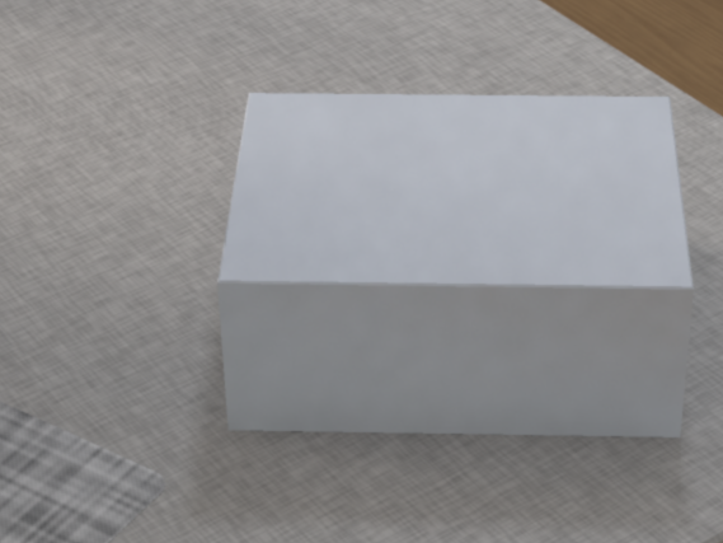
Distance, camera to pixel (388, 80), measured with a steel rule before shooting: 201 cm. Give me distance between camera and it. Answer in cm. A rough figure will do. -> 201 cm
